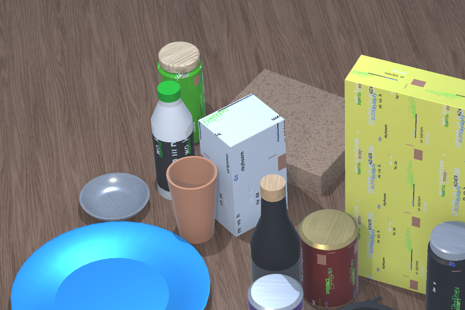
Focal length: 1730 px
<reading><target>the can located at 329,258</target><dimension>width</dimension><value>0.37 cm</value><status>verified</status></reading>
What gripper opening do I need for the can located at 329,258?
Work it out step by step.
0.37 cm can't be right, so I'll go by the picture.
Depth ≈ 215.0 cm
Opposite edges: (300, 258), (358, 258)
Span in pixels = 358 − 300 = 58 px
Actual span = depth × span in pixels ÷ focal length = 215.0 × 58 ÷ 1730 = 7.2 cm
